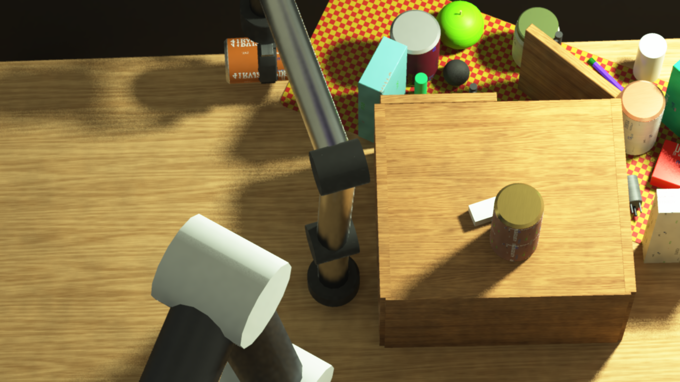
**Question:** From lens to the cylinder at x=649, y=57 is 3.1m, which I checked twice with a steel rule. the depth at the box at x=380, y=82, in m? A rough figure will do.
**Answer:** about 3m

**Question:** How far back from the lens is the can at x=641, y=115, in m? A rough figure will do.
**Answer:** about 3m

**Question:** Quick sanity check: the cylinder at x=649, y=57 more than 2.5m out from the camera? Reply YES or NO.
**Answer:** YES

